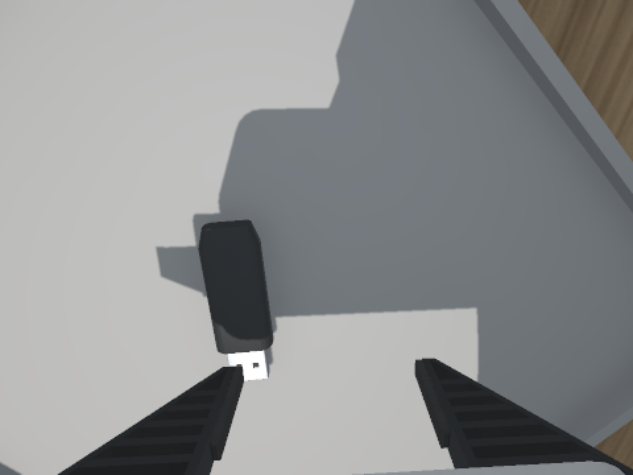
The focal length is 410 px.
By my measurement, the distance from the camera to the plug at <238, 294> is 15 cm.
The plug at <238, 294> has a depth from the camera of 15 cm.
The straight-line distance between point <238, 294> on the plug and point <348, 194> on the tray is 5.4 cm.
